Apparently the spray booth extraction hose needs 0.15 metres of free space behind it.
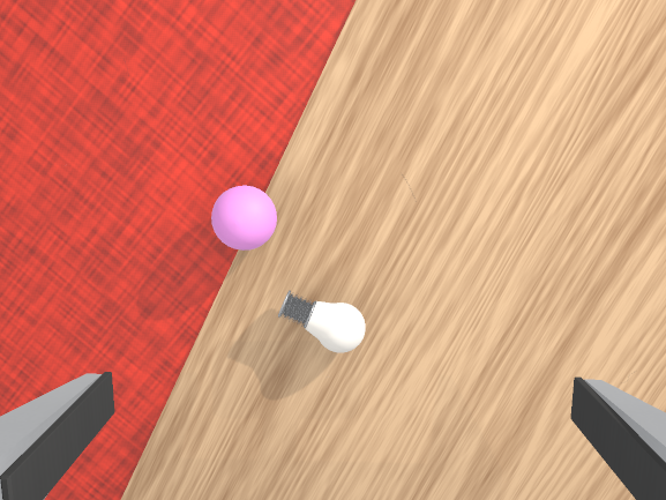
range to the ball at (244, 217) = 0.236 metres
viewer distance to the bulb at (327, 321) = 0.251 metres
